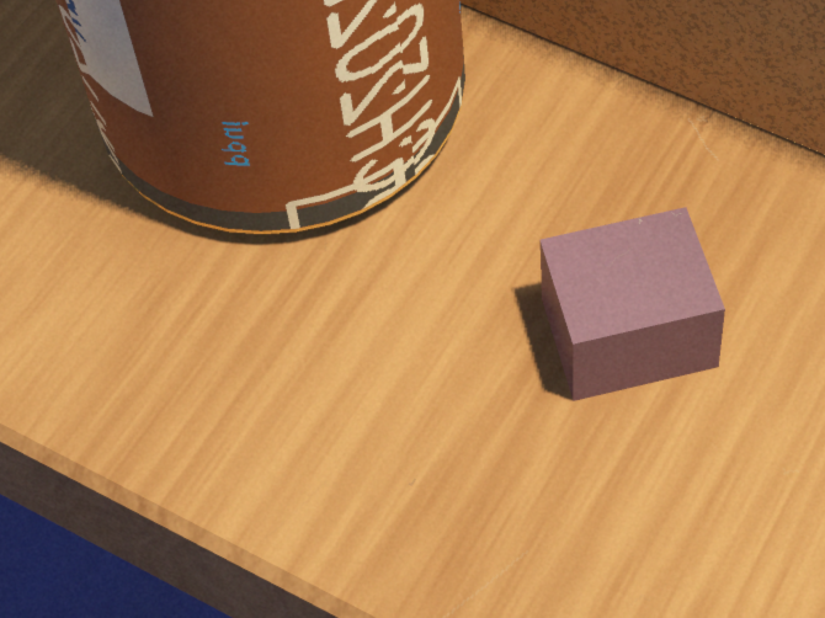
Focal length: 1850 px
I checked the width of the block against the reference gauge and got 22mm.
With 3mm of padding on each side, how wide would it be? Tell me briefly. That comes to 28mm.
